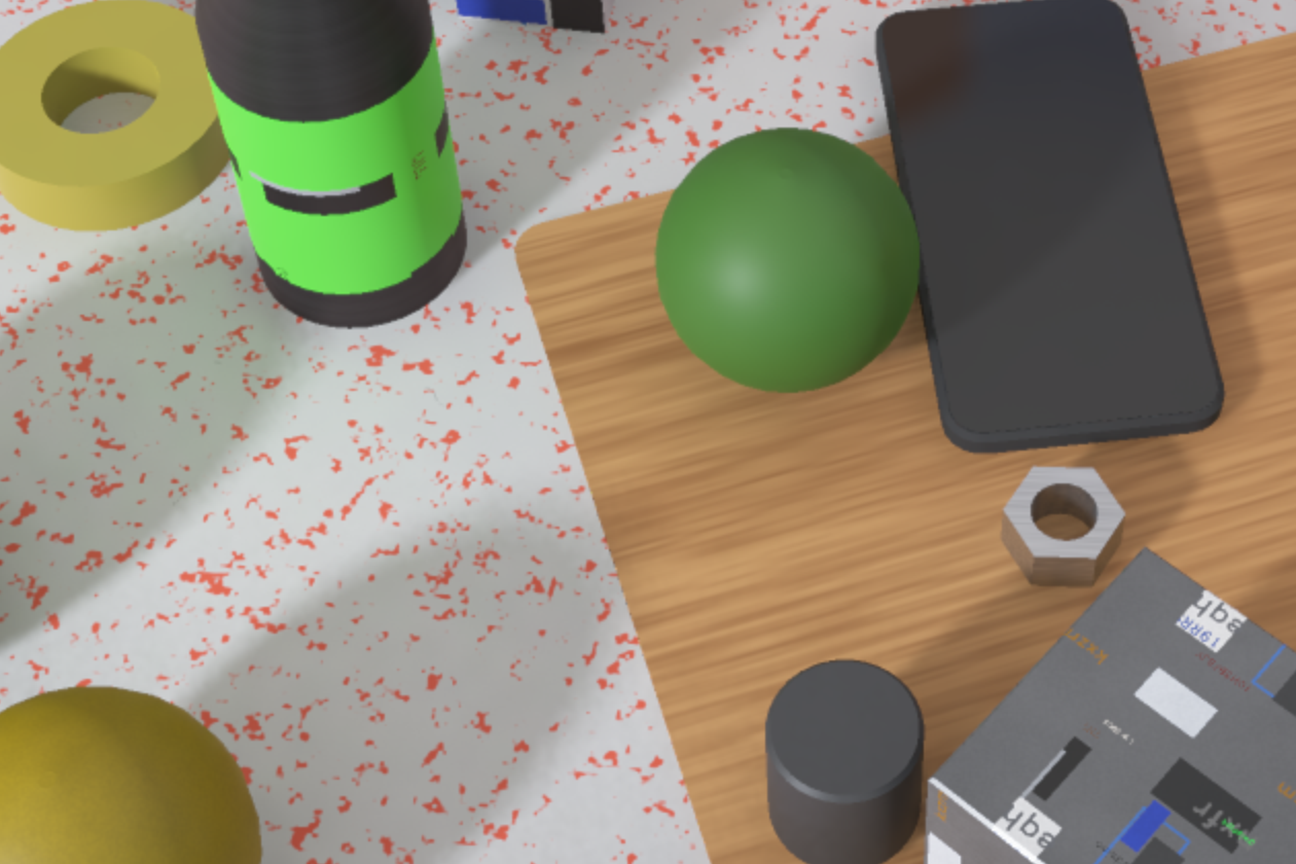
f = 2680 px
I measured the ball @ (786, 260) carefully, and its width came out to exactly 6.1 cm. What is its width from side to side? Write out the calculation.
Physical size: about 6.1 cm (your figure)
No estimate is needed, so the answer is 6.1 cm.
